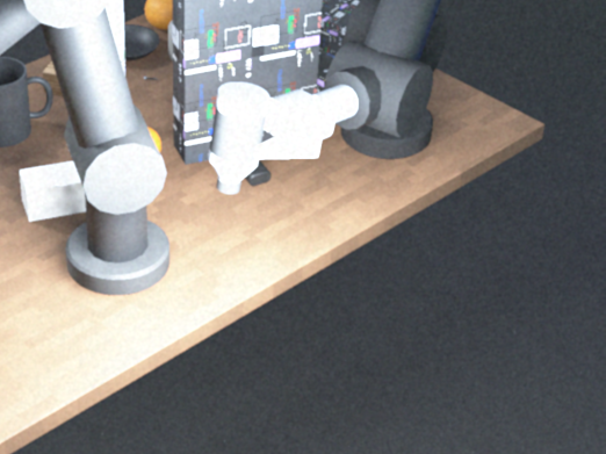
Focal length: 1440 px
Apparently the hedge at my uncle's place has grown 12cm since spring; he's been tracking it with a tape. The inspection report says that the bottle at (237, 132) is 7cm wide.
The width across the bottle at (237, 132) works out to 7cm.
